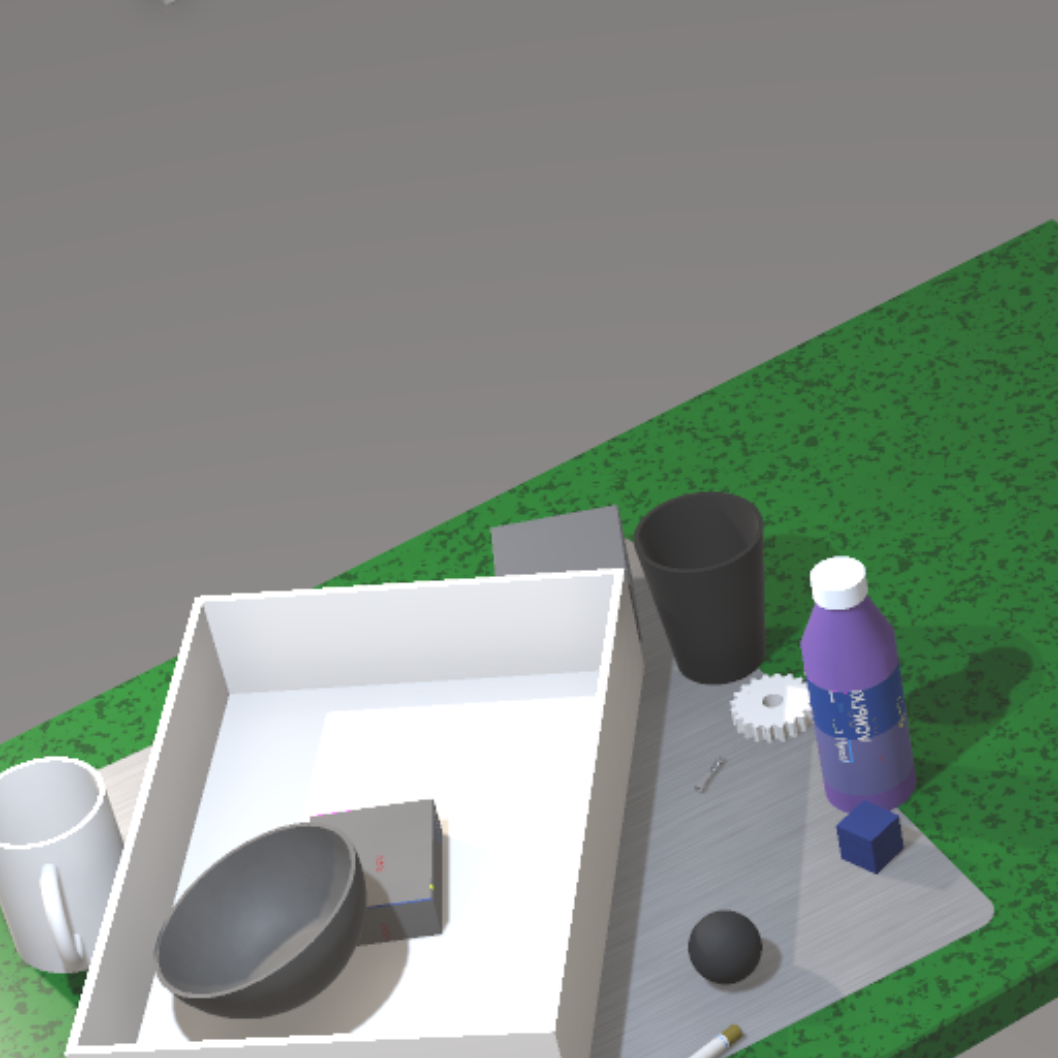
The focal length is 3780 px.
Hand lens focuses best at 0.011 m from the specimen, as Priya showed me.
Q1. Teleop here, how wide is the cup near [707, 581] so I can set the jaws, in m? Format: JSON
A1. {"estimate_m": 0.07}

